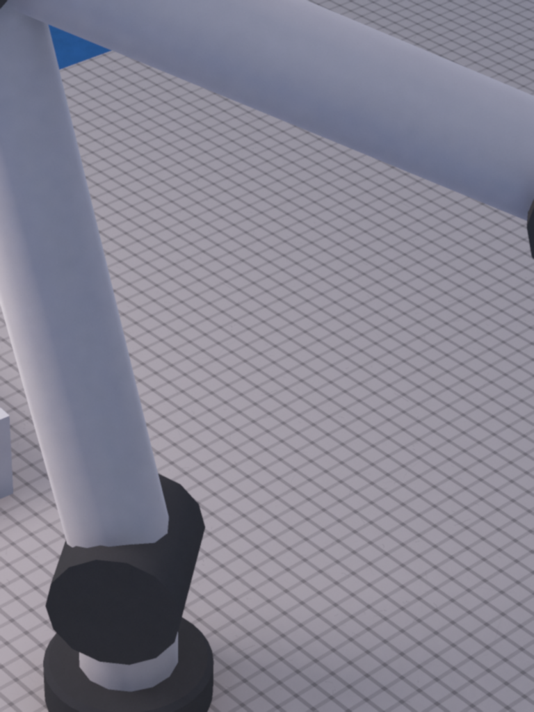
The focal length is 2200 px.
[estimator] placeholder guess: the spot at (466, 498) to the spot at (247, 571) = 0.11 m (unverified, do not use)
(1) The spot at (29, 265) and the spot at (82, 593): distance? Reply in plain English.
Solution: A string stretched from the spot at (29, 265) to the spot at (82, 593) would measure 0.24 m.
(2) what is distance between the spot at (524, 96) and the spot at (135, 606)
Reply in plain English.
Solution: As the crow flies, the spot at (524, 96) to the spot at (135, 606) is 0.42 m.
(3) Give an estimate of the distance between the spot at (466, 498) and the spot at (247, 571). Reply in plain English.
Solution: From the spot at (466, 498) to the spot at (247, 571) it is 0.2 m.
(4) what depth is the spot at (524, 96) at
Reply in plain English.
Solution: The z-distance from the camera to the spot at (524, 96) is 1.25 m.
